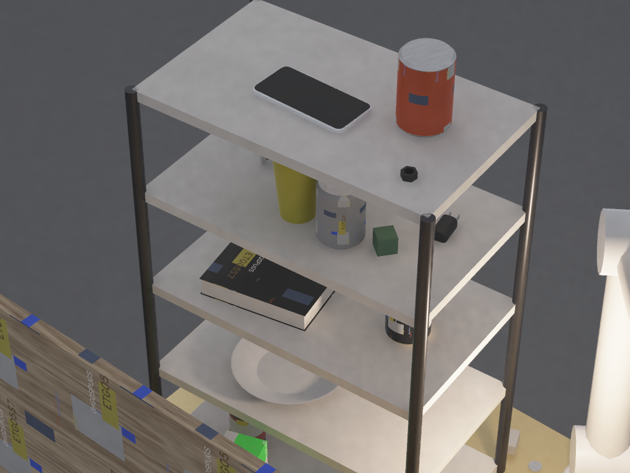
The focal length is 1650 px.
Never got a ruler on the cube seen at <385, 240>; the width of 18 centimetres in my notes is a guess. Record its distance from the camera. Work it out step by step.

Actual size ≈ 3.5 cm
Endpoints: (372, 242), (398, 238)
Size in the image = √((398 − 372)² + (242 − 238)²) = 26 px
Depth = focal length × actual size / size in the image = 1650 × 3.5 / 26 = 222.1 cm
